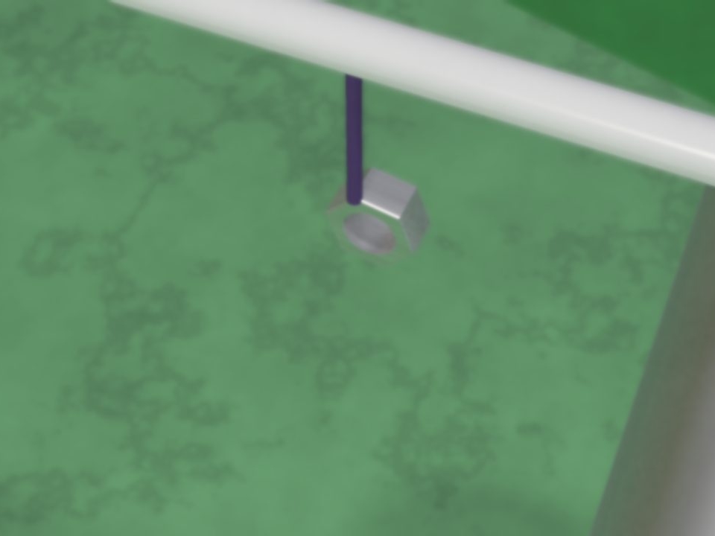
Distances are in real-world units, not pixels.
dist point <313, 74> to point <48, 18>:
13 centimeters
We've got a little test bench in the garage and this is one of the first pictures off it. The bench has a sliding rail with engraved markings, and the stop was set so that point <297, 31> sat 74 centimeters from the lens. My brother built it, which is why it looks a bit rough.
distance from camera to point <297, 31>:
74 centimeters
